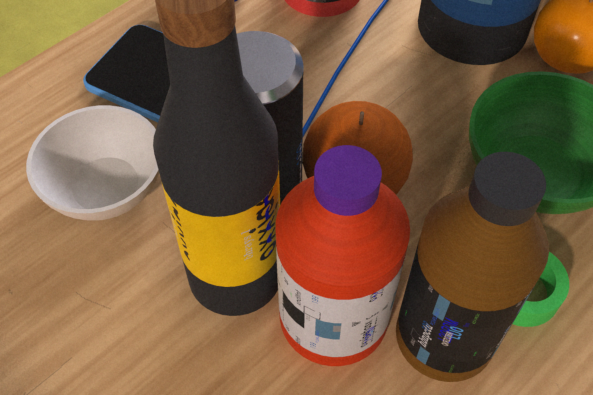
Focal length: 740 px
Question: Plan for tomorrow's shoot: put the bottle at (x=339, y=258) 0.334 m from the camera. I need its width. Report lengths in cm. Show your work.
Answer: Distance from the camera ≈ 36.3 cm
Edge pixels: (276, 255), (405, 255)
Apparent size = 405 − 276 = 129 px
Physical size = distance from the camera × apparent size ÷ focal length = 36.3 × 129 ÷ 740 = 6.3 cm
